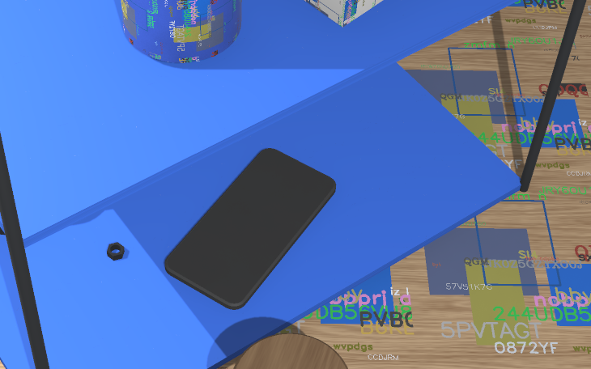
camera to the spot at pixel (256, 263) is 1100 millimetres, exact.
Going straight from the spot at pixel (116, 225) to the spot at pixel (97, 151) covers 333 millimetres.
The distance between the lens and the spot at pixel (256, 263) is 1100 millimetres.
